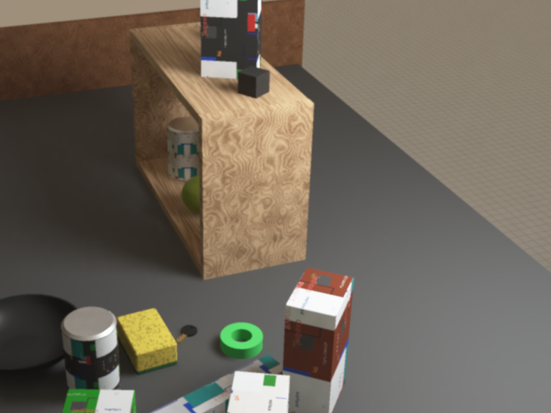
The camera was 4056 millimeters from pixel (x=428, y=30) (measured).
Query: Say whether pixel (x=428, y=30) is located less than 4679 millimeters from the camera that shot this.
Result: Yes
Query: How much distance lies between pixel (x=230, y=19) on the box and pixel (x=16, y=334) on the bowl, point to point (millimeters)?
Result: 438 millimeters
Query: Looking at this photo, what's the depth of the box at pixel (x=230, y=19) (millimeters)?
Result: 1056 millimeters
